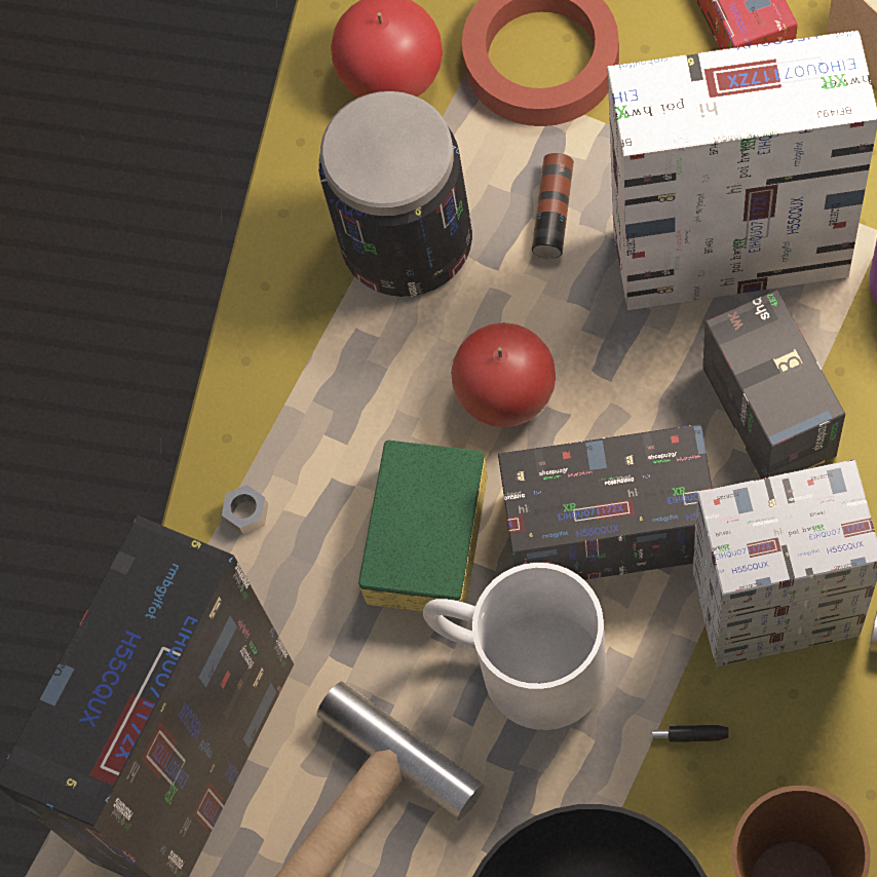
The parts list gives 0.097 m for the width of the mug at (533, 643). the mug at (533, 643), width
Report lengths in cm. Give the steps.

Real span = 9.7 cm (as stated)
There's nothing to calculate: the width is 9.7 cm.
